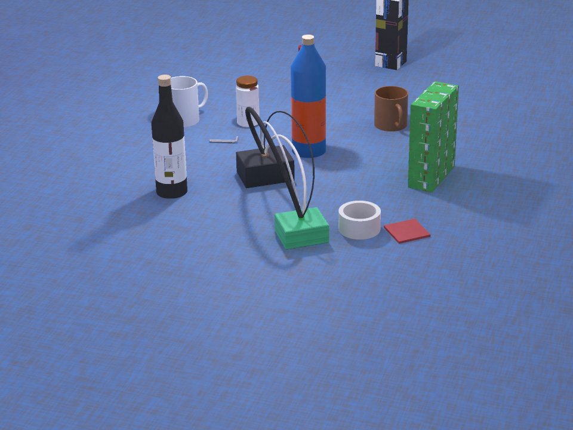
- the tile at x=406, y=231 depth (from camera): 3 meters
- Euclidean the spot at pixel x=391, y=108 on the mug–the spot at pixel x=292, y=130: 0.3 meters
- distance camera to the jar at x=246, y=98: 3.5 meters
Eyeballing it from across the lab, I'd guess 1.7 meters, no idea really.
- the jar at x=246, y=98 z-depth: 3.5 meters
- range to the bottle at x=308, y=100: 3.3 meters
